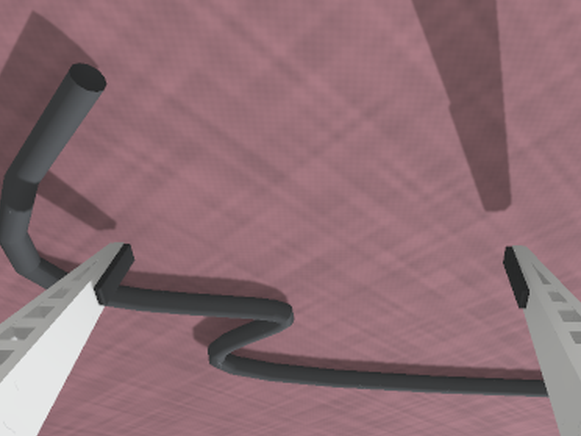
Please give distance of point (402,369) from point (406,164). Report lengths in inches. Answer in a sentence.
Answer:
Taking depth into account, point (402,369) and point (406,164) are 4 inches apart.
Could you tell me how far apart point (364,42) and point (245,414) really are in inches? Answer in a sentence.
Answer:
Point (364,42) and point (245,414) are 7 inches apart.
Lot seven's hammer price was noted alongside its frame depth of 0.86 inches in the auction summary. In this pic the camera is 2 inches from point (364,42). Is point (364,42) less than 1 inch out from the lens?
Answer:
No
